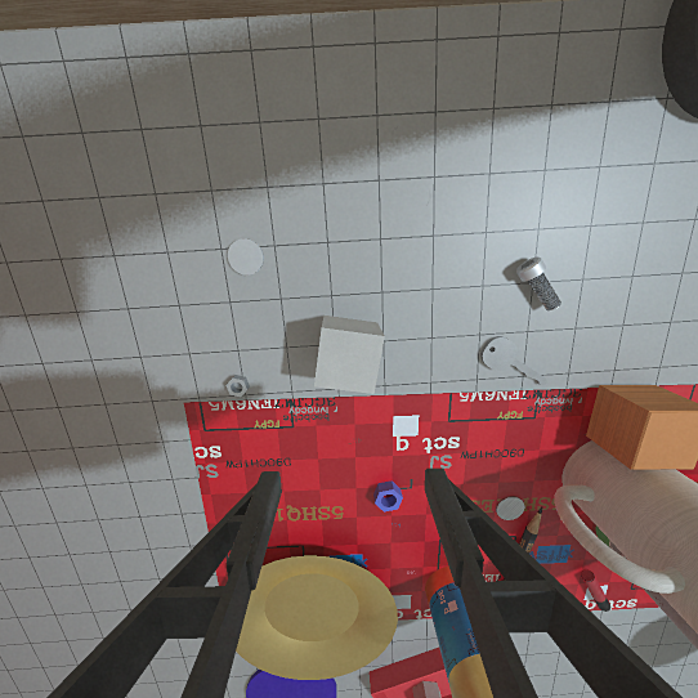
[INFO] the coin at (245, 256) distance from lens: 8.2 inches
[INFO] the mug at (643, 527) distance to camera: 7.8 inches
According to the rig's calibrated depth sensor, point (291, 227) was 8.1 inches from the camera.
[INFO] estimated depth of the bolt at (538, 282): 8.2 inches
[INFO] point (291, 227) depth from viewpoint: 8.1 inches
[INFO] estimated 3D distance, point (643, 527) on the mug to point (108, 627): 17.1 inches
